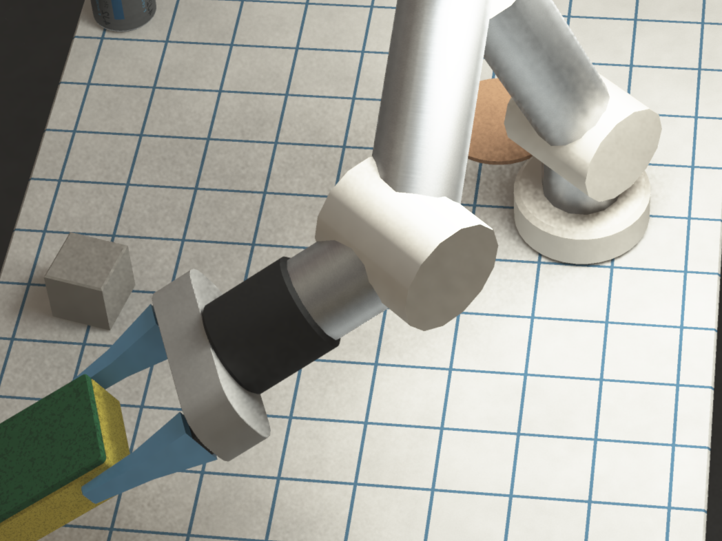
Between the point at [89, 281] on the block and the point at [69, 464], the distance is 1 foot.
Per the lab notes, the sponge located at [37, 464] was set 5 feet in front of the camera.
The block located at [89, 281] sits 6 feet from the camera.
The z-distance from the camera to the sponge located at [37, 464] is 5 feet.
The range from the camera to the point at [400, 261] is 5 feet.
